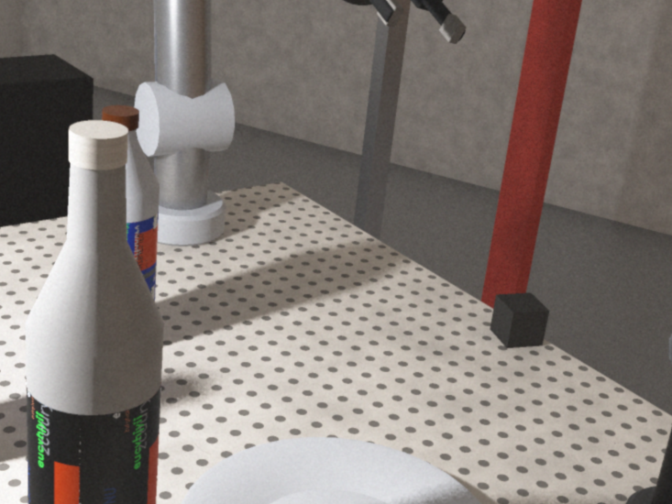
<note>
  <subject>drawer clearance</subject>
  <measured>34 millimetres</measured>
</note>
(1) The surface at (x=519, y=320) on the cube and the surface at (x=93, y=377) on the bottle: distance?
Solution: 531 millimetres.
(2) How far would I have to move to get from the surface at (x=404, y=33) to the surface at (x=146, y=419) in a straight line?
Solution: 1735 millimetres.
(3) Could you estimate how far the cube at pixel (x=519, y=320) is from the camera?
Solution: 1014 millimetres.
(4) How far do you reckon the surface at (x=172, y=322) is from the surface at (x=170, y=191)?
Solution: 199 millimetres.
